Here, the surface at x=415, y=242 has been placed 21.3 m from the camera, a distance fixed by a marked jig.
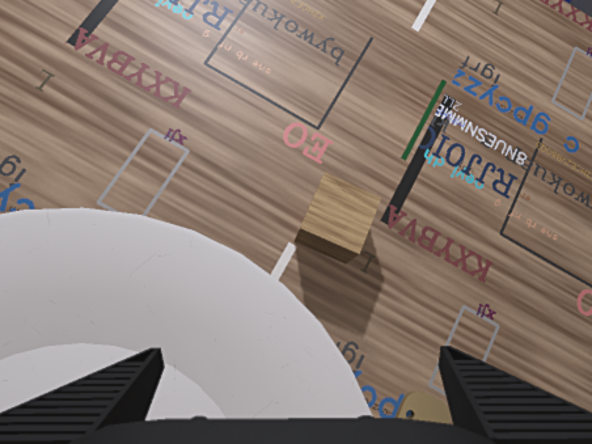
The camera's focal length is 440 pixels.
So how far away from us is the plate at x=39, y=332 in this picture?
Approx. 18.1cm.

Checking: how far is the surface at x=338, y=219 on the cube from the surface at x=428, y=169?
Approx. 7cm.

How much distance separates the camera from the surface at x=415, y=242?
Roughly 21.3cm. The 21.3 m figure must have the wrong number or unit.

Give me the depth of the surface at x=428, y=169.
Approx. 22.3cm.

